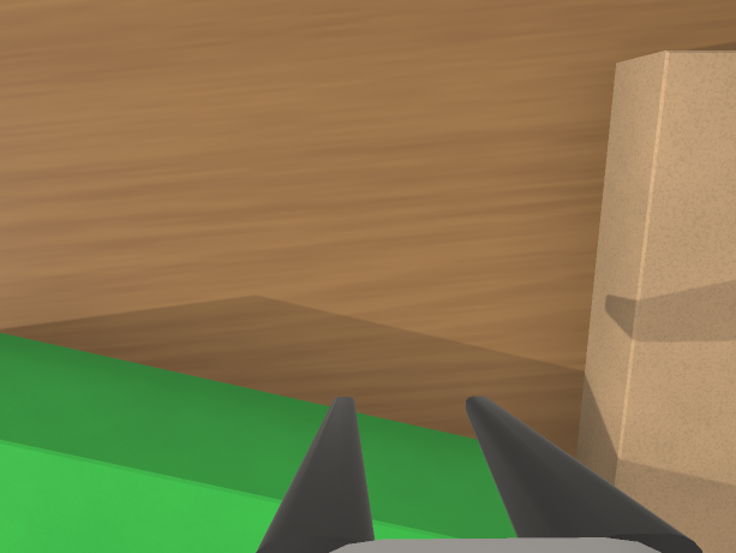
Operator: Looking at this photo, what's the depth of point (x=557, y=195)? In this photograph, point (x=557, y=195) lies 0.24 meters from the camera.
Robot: 0.24 meters
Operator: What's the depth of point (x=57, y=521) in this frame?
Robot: 0.177 meters
